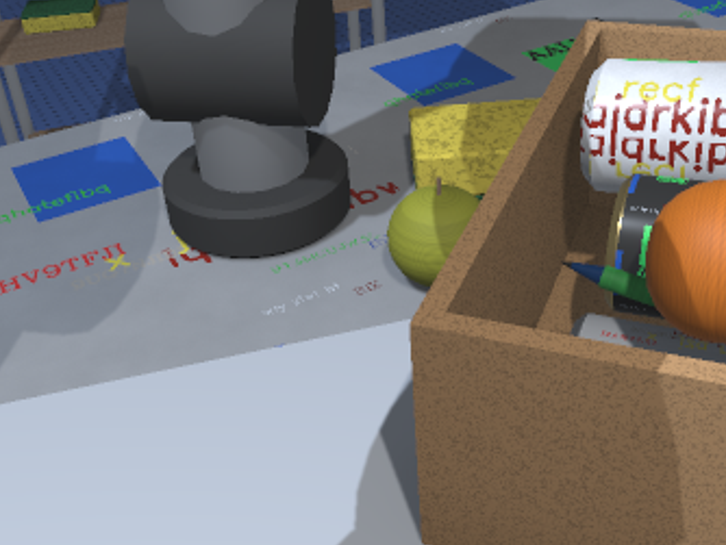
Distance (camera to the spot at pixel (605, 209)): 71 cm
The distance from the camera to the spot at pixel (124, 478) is 53 cm.
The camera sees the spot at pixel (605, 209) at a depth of 71 cm.
